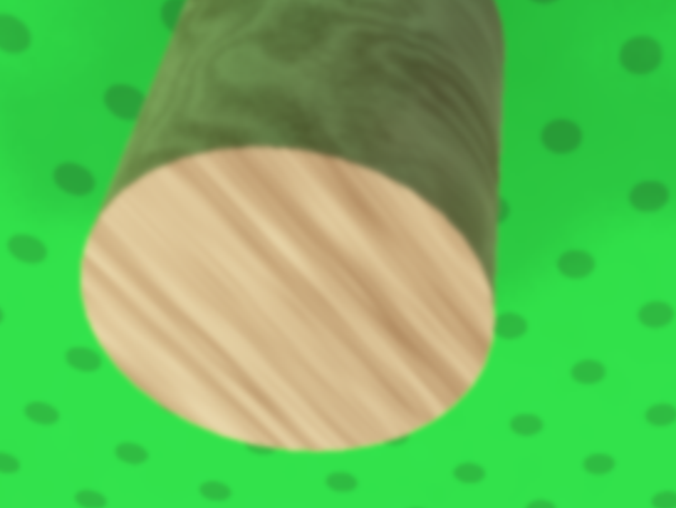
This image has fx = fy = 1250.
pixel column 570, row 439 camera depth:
21.6 centimetres
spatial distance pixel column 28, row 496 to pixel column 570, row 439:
10.2 centimetres
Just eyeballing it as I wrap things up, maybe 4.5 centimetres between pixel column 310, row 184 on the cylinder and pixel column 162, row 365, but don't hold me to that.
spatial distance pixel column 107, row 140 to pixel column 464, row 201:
7.6 centimetres
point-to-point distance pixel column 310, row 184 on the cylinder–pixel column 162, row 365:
3 centimetres
